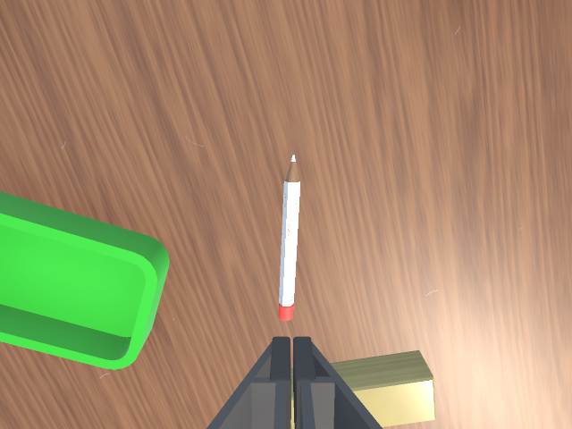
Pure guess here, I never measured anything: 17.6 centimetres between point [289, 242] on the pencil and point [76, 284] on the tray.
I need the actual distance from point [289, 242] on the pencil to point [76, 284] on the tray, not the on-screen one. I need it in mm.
149 mm
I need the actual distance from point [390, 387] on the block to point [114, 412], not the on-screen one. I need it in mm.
209 mm
